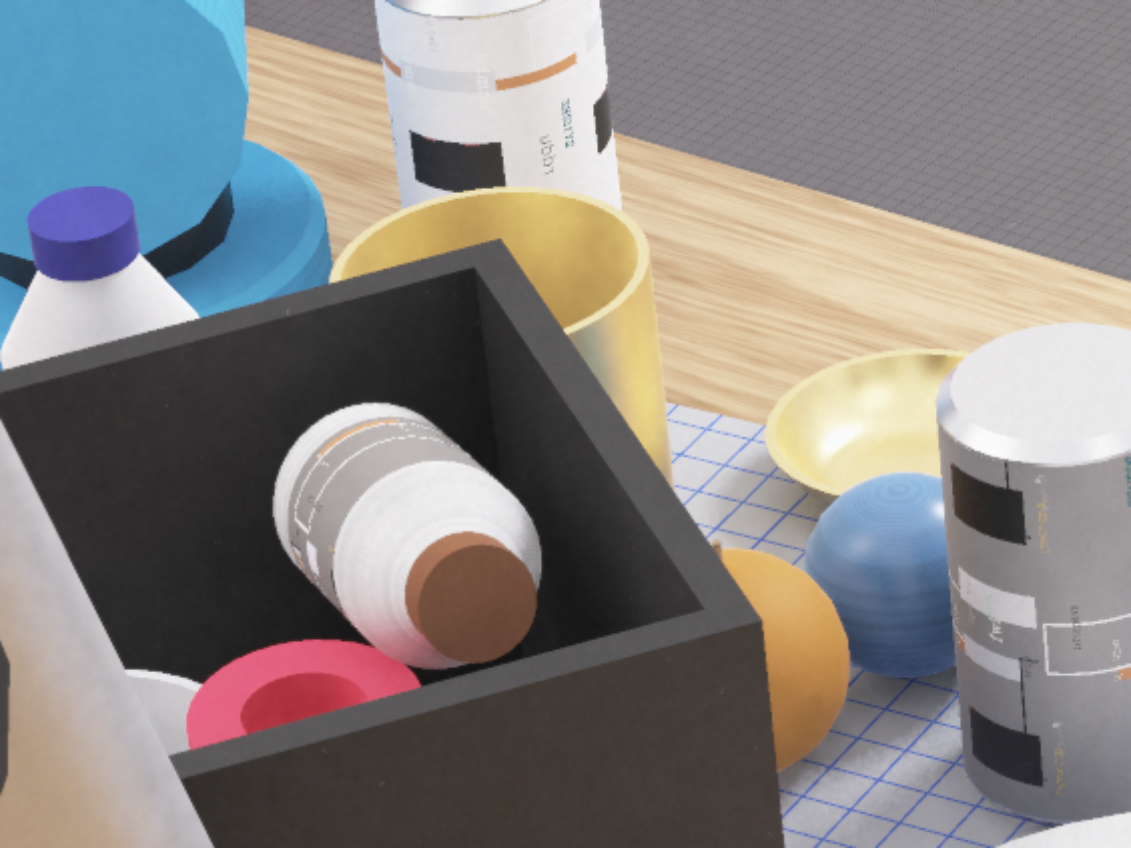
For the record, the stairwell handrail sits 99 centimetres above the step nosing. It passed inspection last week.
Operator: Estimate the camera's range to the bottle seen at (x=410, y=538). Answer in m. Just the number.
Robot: 1.62
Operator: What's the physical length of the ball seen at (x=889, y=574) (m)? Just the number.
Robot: 0.05
